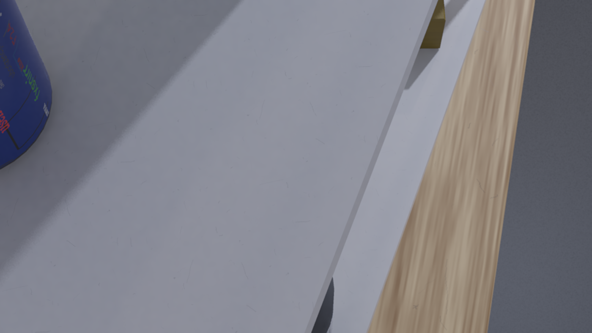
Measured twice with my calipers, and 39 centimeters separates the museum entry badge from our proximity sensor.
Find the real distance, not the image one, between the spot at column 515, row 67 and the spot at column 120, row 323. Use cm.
46.9 centimeters
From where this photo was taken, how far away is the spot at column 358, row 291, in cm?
61.6 centimeters
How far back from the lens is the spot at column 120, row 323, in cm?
29.5 centimeters
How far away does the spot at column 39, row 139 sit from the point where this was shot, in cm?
32.1 centimeters
